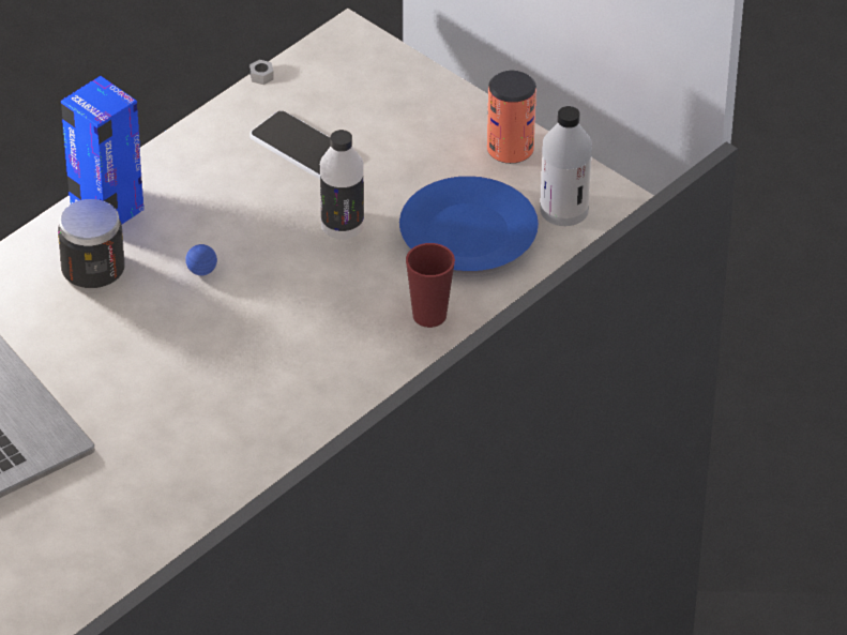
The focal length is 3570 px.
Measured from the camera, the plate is 4.91 metres away.
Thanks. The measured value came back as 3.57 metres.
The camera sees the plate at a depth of 3.57 metres.
